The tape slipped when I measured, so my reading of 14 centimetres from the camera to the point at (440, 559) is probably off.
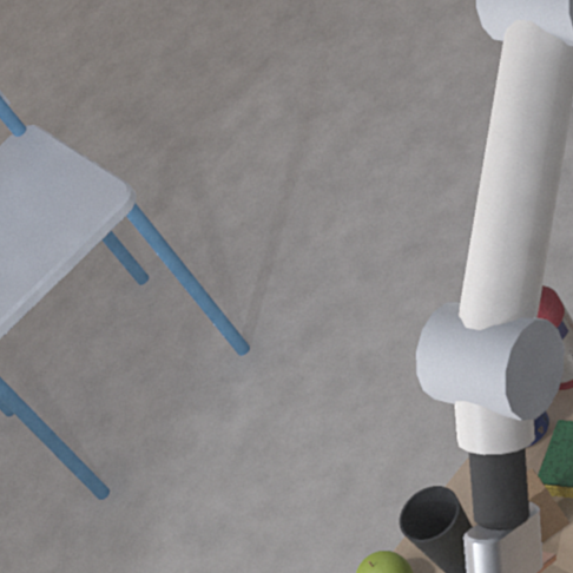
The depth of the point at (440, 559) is 202 centimetres.
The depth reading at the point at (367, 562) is 207 centimetres.
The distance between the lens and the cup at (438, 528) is 207 centimetres.
